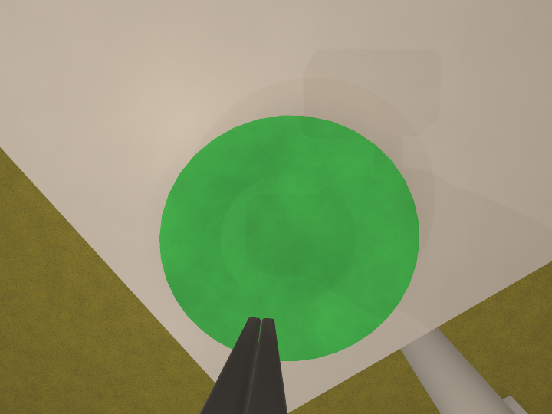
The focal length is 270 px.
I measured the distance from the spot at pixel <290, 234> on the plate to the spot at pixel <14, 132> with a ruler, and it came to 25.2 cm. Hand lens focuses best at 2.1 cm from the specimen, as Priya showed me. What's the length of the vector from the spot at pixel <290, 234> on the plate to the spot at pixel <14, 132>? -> I get 25.2 cm.
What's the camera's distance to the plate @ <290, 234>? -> The depth is 24.7 cm.
